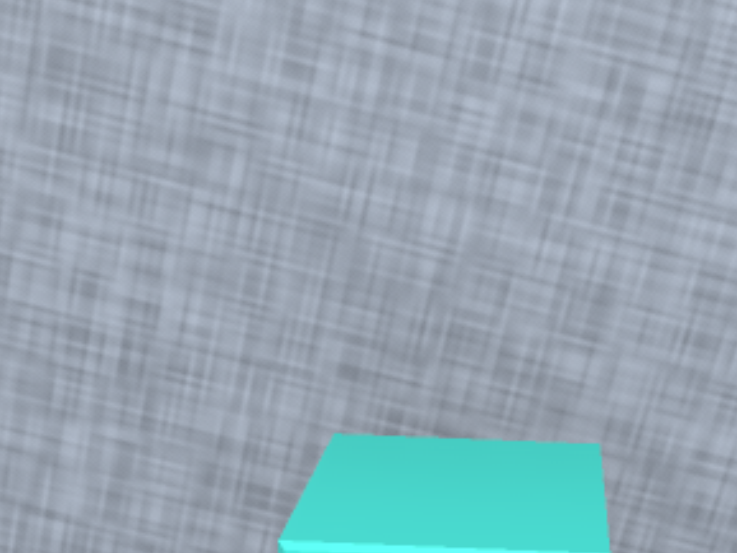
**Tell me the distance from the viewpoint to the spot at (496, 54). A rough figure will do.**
about 16 cm

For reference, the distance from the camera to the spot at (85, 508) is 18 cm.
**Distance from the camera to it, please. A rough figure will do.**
18 cm

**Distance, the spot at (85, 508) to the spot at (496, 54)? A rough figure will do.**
about 9 cm

